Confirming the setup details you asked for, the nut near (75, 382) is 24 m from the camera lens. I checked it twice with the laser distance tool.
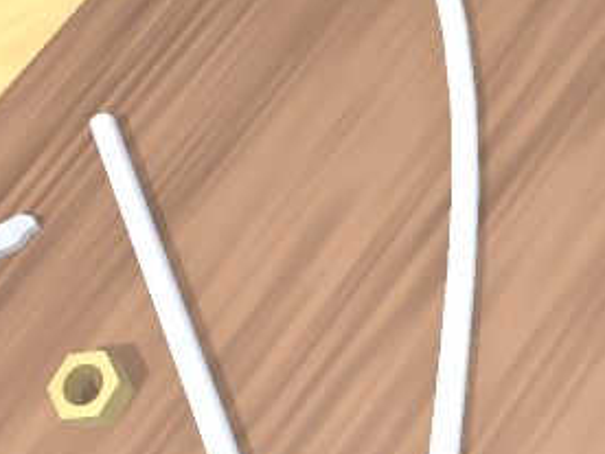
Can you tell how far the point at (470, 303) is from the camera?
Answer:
21.5 centimetres
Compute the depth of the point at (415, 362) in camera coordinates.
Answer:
21.8 centimetres
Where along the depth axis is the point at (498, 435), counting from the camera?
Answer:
20.4 centimetres
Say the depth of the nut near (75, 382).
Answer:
About 23.7 centimetres, going by the photo. Is 24 m a typo?
